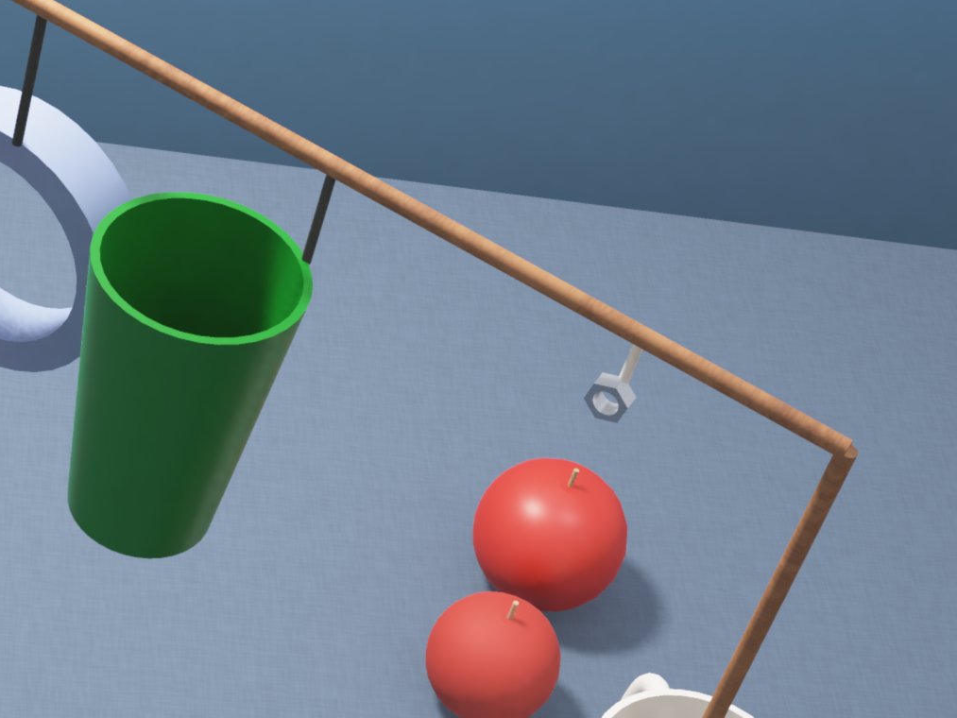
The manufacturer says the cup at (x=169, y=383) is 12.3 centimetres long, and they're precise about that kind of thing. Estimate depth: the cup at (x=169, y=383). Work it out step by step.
Actual size = 12.3 cm (given)
Endpoints: (84, 531), (231, 201)
Apparent size = √((231 - 84)² + (531 - 201)²) = 361 px
Focal length ≈ 2750 px
Depth = focal length · actual size / apparent size = 2750 · 12.3 / 361 = 93.7 cm
